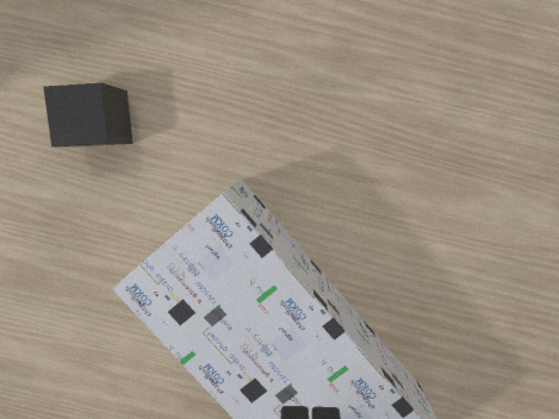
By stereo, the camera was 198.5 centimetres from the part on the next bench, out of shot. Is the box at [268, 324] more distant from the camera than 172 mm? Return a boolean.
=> True
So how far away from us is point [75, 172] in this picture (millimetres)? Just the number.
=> 283
